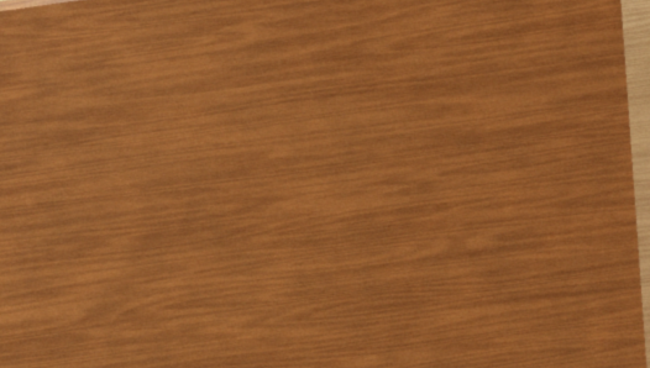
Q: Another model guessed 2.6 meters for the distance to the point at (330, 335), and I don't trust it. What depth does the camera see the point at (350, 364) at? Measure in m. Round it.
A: 3.4
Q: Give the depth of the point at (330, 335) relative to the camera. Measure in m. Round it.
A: 3.4
